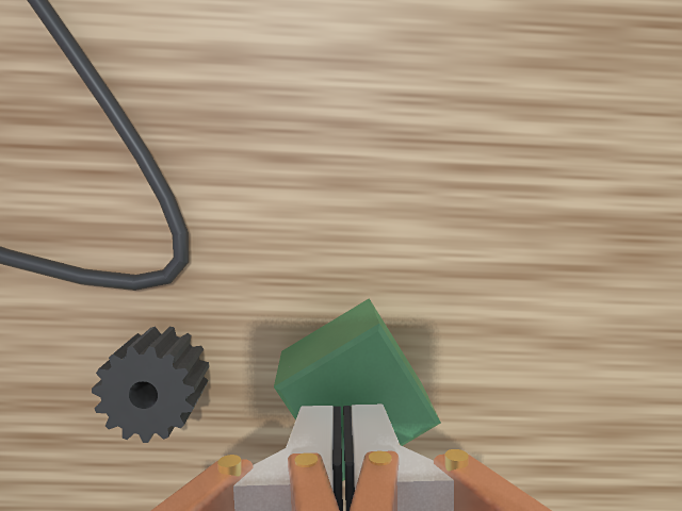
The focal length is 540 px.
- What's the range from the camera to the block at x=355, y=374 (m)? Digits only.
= 0.143
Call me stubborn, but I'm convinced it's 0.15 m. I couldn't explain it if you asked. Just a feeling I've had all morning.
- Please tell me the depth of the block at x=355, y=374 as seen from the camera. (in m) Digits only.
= 0.143
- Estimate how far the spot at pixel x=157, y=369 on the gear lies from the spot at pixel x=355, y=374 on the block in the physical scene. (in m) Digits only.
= 0.057
